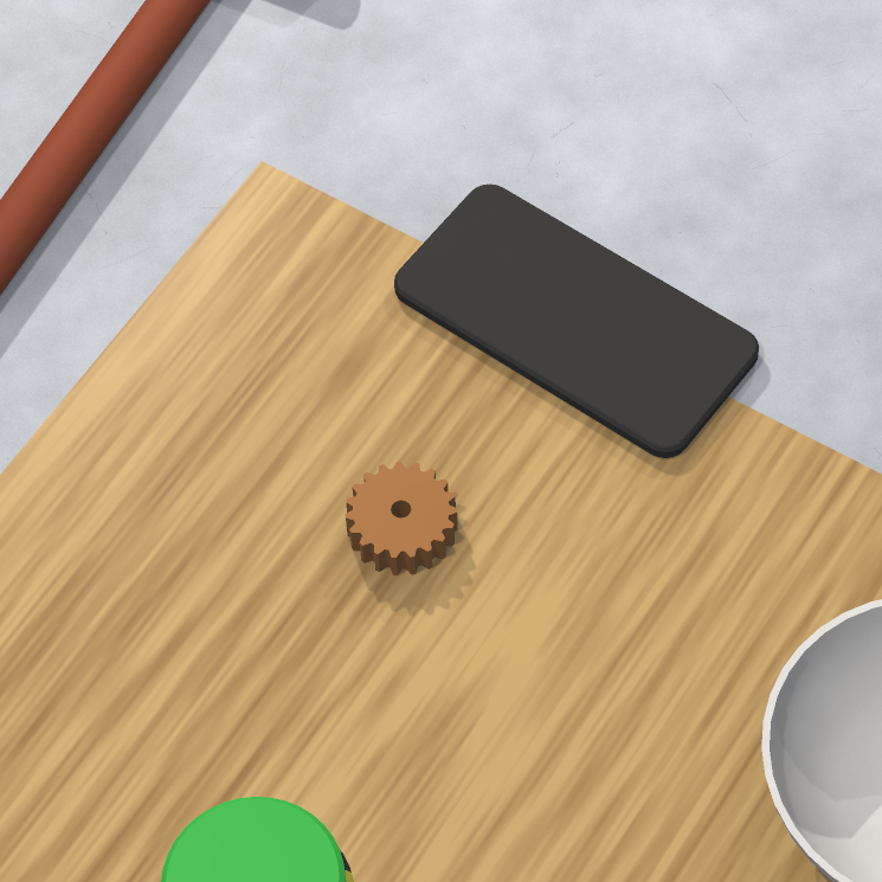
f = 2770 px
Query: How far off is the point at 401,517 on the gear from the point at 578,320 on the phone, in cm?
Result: 13 cm
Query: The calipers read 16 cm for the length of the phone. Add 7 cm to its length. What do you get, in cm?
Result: 23 cm
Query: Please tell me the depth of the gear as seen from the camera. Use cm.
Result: 120.2 cm
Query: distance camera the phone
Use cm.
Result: 126.4 cm
